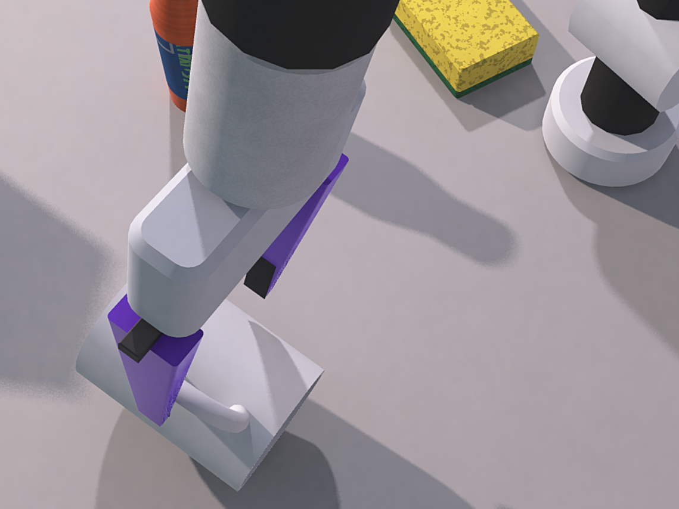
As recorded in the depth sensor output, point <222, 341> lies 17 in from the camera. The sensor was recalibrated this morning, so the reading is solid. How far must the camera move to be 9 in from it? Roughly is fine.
8 in.

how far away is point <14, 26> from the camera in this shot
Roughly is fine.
24 in.

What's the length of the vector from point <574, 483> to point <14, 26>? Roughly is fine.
18 in.

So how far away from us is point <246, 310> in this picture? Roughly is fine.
21 in.

